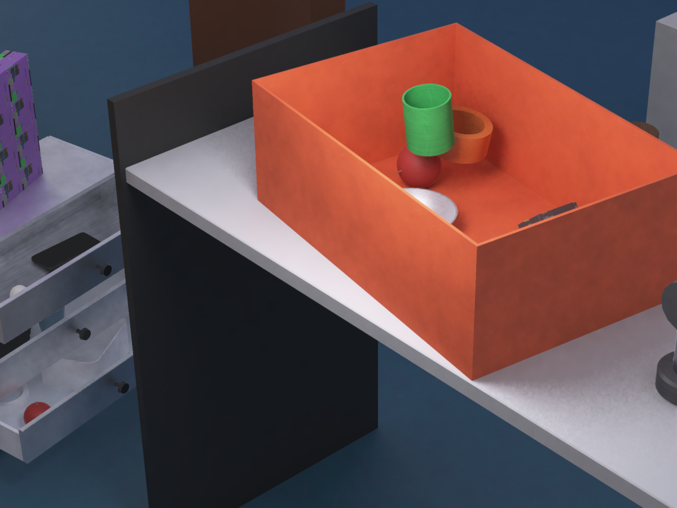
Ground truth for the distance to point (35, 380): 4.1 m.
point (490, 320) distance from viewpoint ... 2.53 m
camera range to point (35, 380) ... 4.1 m
